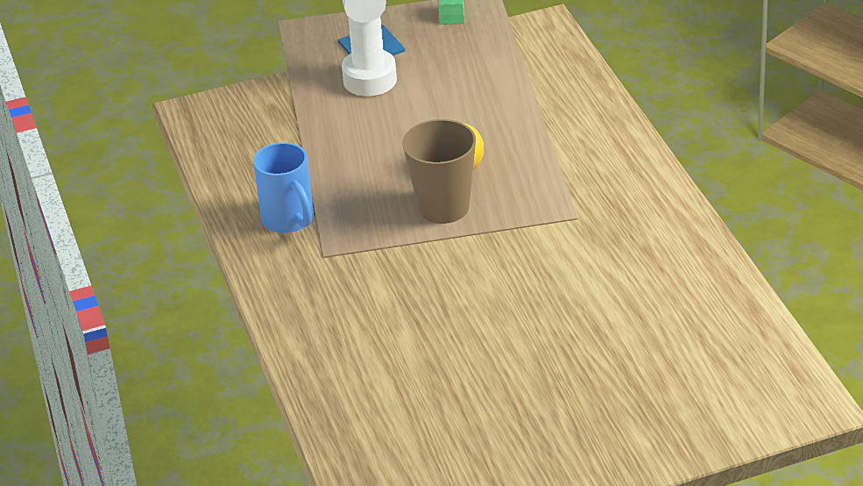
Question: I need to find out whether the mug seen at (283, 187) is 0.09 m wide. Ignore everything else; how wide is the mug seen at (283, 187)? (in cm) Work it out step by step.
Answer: Distance from the camera ≈ 266.2 cm
Edges: (257, 191), (309, 184)
Apparent size = √((309 − 257)² + (191 − 184)²) = 52 px
Focal length ≈ 2200 px
Actual size = distance from the camera × apparent size / focal length = 266.2 × 52 / 2200 = 6.3 cm
